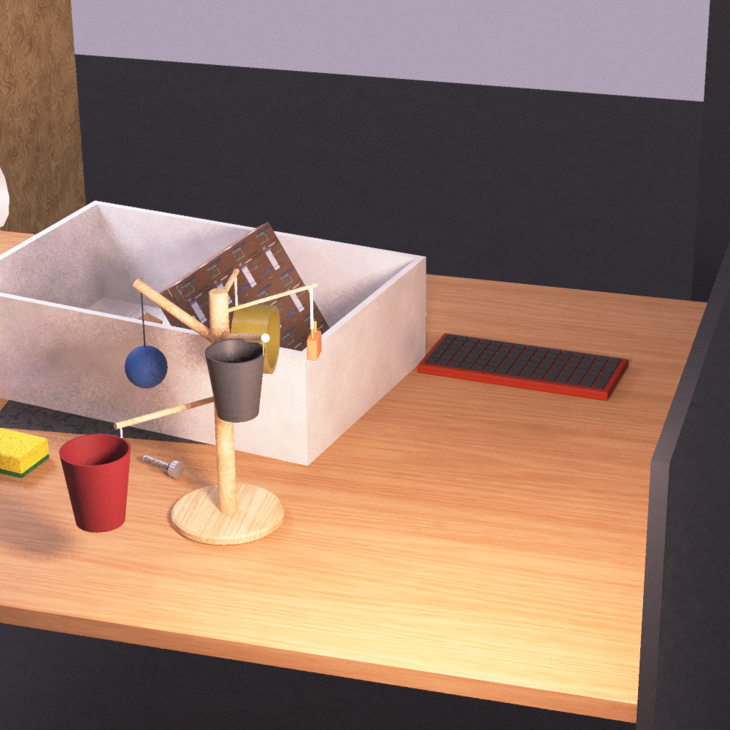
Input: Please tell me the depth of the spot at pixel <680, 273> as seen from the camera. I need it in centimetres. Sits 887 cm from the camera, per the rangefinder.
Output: 887 cm
